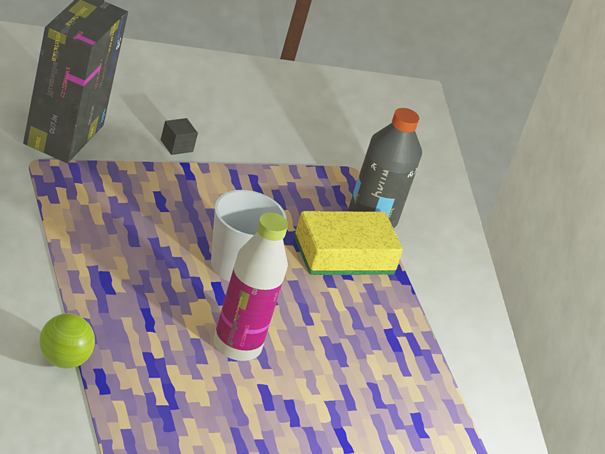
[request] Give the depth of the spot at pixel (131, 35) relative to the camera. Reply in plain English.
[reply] Depth: 373 cm.
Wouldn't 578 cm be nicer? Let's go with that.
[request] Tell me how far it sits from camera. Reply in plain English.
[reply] About 373 cm.
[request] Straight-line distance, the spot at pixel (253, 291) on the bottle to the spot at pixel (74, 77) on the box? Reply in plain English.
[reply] Close to 36 cm.
